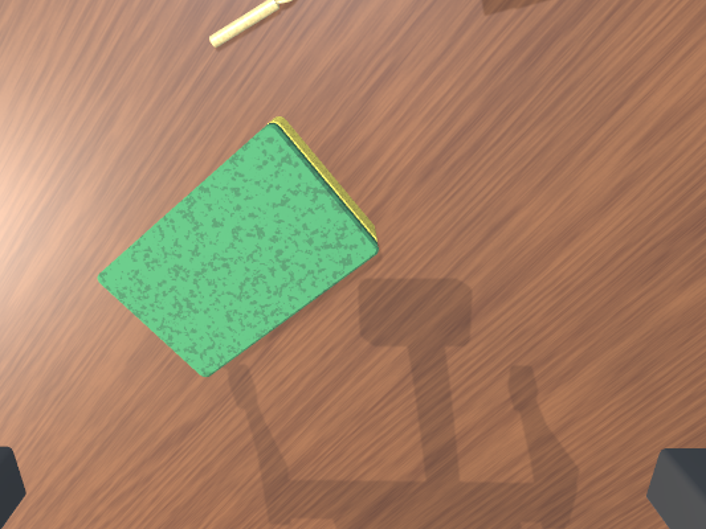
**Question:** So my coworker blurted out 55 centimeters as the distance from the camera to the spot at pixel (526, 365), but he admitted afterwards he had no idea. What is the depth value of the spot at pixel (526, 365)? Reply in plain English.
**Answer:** Estimated at 22 centimeters.

